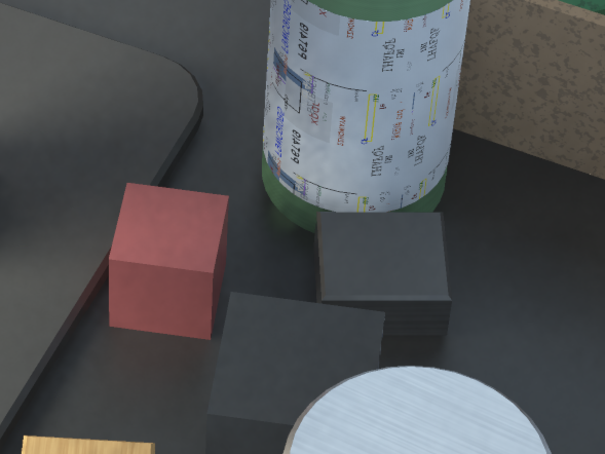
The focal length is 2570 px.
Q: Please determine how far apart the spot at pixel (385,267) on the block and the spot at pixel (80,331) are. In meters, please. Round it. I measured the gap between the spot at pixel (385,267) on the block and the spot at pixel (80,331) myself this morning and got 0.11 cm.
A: 0.11 cm can't be right. It looks like about 0.11 meters.
